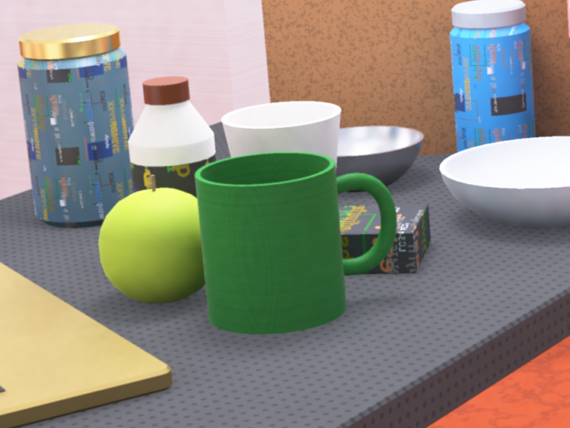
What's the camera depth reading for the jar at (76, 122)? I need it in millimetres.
1376 millimetres.

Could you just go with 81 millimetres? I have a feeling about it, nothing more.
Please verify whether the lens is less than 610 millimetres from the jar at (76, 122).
No.

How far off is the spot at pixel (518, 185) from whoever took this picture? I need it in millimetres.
1370 millimetres.

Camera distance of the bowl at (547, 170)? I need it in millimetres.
1378 millimetres.

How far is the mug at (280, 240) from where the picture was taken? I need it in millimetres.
1114 millimetres.

